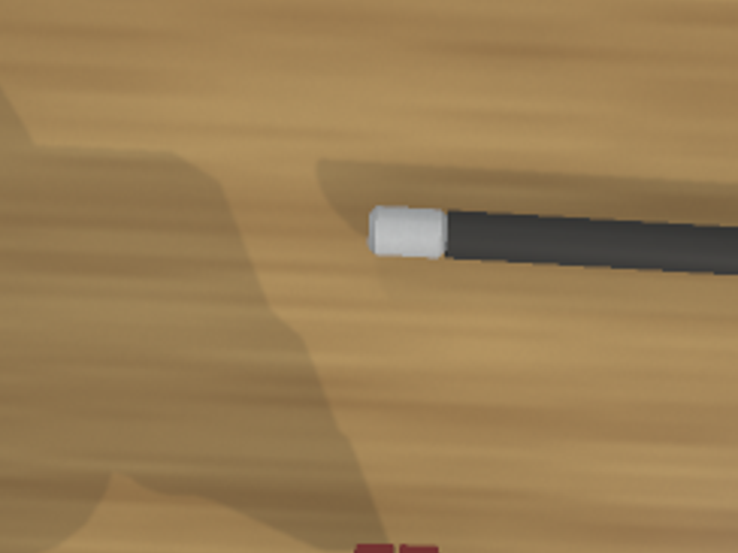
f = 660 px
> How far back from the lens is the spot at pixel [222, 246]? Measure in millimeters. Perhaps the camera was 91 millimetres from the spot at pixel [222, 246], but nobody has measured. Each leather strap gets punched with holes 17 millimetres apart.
~104 mm
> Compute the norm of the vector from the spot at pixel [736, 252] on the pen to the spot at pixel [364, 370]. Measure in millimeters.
~57 mm
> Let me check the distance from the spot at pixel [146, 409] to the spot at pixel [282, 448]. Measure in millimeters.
~23 mm
